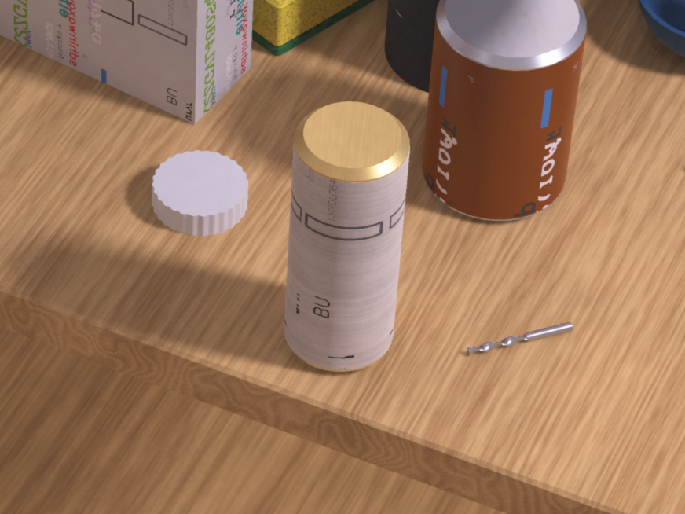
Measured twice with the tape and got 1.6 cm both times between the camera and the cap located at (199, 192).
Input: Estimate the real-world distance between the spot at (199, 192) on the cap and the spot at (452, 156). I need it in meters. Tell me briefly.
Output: Close to 0.13 m.
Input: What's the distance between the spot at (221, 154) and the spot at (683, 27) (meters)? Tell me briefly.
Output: About 0.27 m.
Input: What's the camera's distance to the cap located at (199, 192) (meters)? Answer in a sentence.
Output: I think there's been a mix-up: it looks like 1.55 m, not 1.6 cm.
